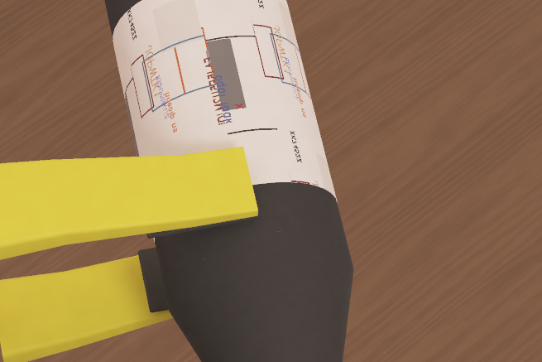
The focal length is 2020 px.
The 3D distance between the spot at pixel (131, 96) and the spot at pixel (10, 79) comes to 61.9 in.
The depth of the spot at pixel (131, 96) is 25.8 in.
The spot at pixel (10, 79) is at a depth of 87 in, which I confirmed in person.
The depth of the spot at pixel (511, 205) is 83.8 in.
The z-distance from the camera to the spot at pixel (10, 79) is 87 in.
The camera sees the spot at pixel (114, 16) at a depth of 26.3 in.
